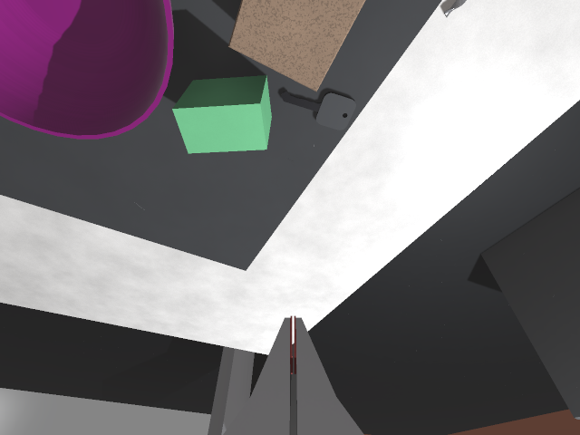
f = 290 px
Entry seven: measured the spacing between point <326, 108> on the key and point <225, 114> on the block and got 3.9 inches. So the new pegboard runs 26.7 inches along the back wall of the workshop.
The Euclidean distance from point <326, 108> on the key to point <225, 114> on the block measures 3.9 inches.
